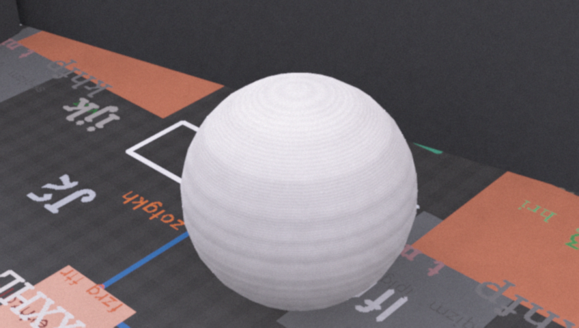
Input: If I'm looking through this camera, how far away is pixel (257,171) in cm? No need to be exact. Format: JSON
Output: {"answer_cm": 27}
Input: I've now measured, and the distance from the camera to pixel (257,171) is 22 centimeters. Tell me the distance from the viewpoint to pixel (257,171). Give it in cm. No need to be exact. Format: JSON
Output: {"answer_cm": 22}
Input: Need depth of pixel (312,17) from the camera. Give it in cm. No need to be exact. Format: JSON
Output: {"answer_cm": 31}
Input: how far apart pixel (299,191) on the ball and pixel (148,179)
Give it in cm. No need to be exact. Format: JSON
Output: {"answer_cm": 9}
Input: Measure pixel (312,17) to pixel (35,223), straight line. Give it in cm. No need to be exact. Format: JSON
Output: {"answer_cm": 10}
